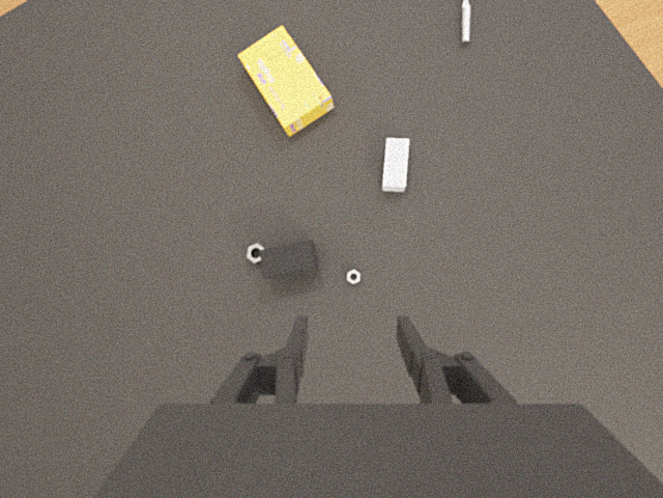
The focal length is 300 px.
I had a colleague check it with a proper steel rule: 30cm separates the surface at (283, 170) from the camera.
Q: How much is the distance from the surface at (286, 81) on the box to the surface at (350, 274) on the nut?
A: 19.3cm.
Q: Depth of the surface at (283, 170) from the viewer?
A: 30cm.
